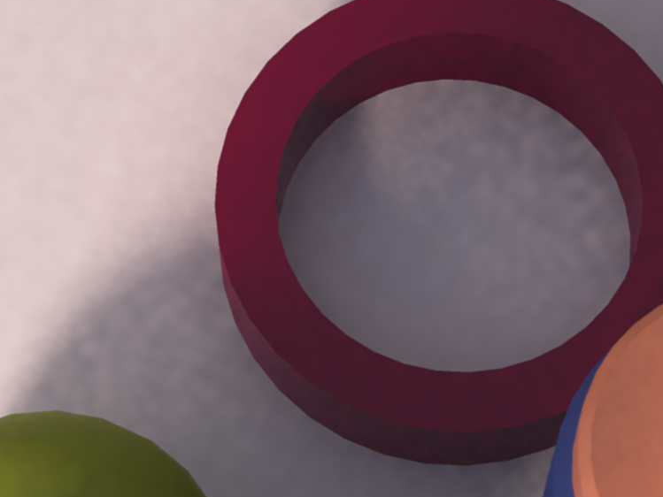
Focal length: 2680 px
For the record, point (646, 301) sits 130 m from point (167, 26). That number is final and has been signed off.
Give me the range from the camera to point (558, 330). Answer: 570 millimetres
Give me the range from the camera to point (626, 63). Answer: 566 millimetres
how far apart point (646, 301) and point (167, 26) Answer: I think there's been a mix-up: it looks like 127 millimetres, not 130 m.
